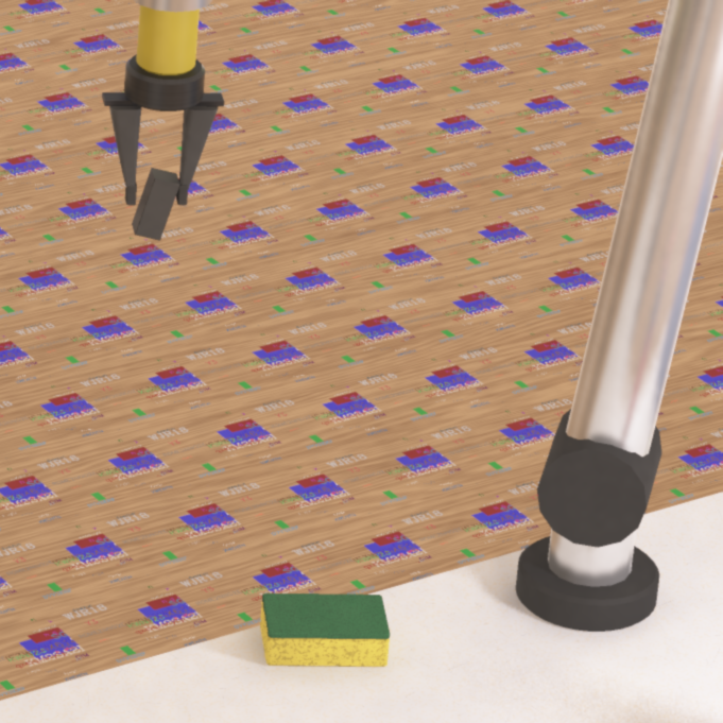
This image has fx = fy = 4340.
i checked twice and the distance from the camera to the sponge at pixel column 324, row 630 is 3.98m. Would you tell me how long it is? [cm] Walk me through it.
Depth = 398.0 cm, as given
Opposite edges: (261, 630), (389, 630)
Size in pixels = 389 - 261 = 128 px
True size = depth * size in pixels / focal length = 398.0 * 128 / 4340 = 11.7 cm
